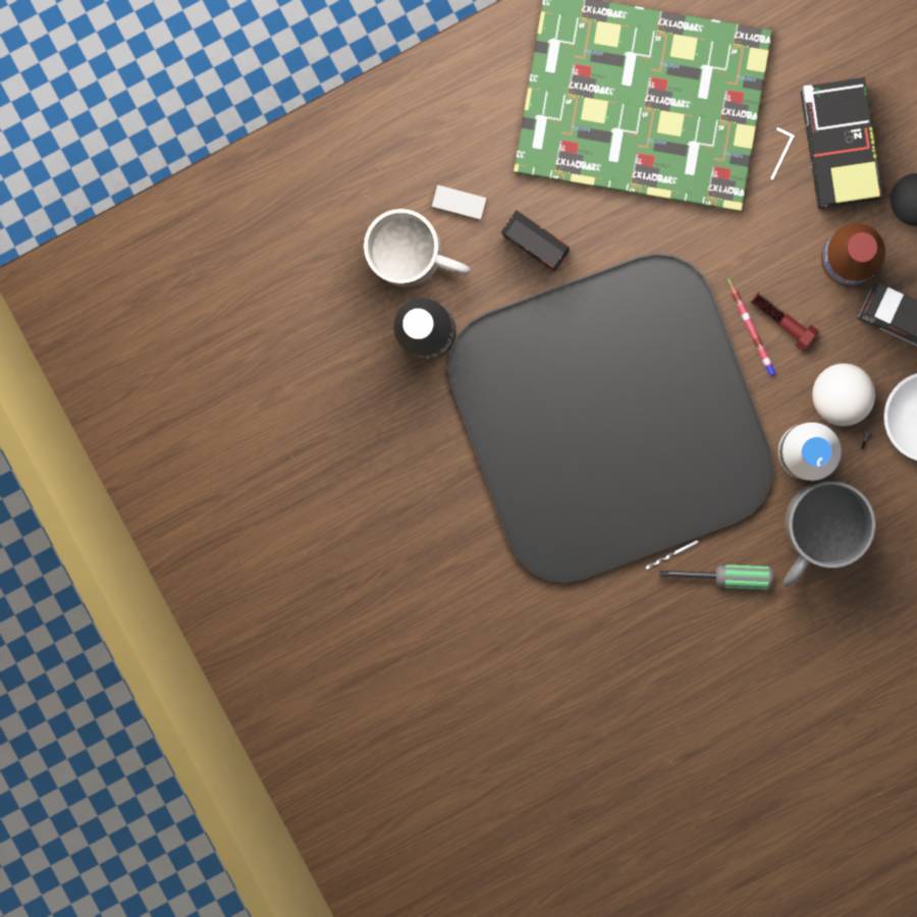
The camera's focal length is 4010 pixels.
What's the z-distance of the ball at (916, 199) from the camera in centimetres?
About 426 centimeters

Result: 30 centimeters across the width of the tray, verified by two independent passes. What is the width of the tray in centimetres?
30 centimeters

